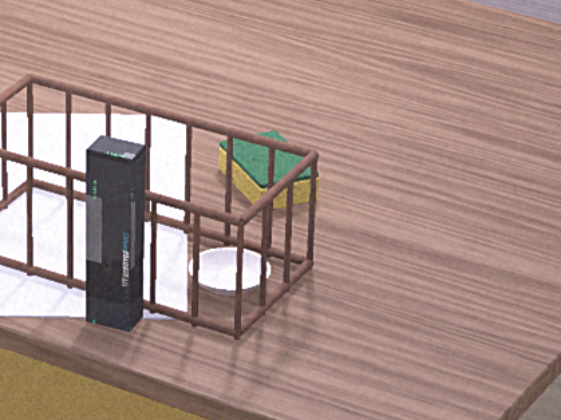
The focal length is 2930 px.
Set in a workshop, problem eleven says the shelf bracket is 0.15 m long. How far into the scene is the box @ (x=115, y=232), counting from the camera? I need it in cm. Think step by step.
Actual size ≈ 5.8 cm
Edges: (86, 233), (143, 233)
Size in the image = 143 − 86 = 57 px
Depth = focal length × actual size ÷ size in the image = 2930 × 5.8 ÷ 57 = 298.1 cm
